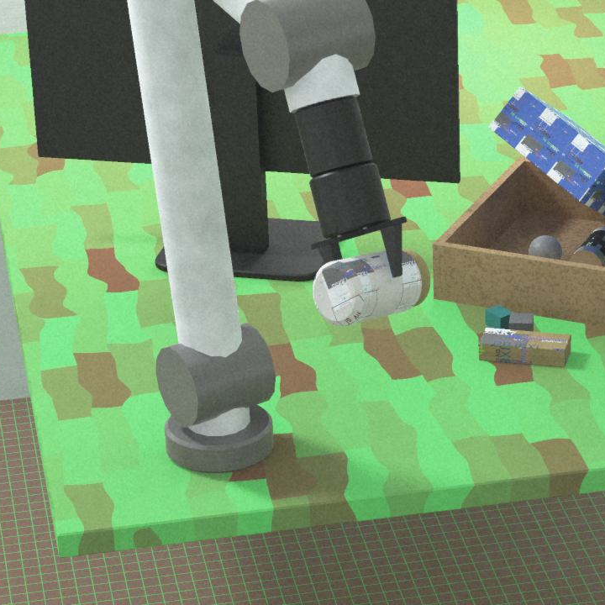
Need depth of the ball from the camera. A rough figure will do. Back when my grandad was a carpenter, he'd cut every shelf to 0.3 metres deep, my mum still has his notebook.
about 3.5 metres
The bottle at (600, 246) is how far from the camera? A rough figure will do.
about 3.5 metres
